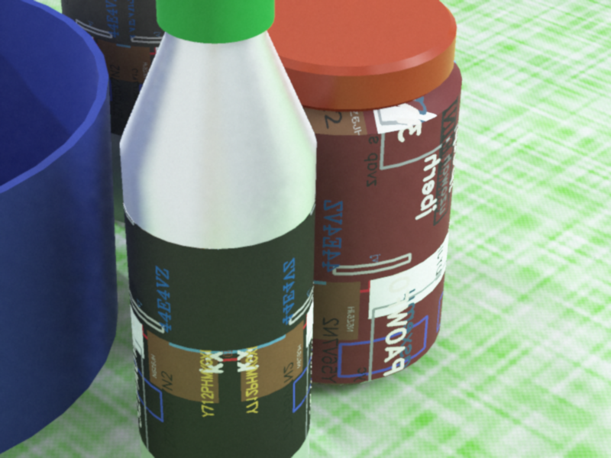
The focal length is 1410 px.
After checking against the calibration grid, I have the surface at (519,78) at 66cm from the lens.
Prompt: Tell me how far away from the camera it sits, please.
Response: 66cm

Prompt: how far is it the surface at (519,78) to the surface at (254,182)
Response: ~32.4cm

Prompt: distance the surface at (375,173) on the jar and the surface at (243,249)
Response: ~6.8cm

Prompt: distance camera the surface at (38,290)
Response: ~42.8cm

